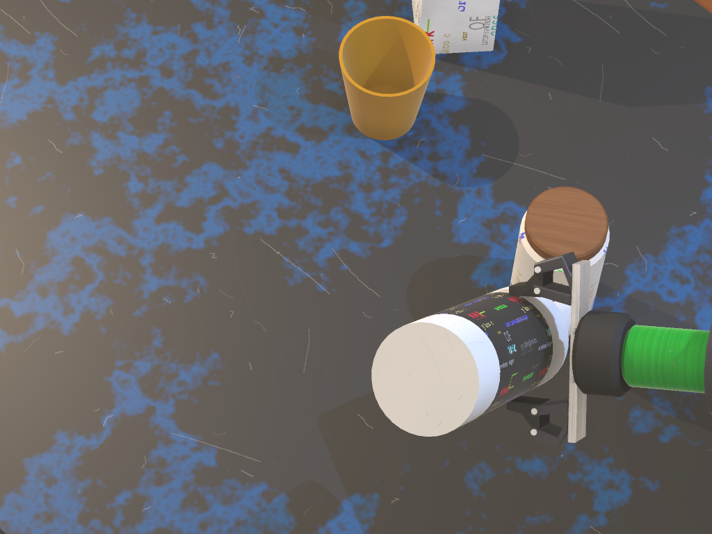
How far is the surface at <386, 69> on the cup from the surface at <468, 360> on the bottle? Looks like 70 cm.
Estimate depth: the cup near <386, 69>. Close to 215 cm.
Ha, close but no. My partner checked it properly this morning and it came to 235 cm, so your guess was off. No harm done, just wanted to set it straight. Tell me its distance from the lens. It's 235 cm, as stated.
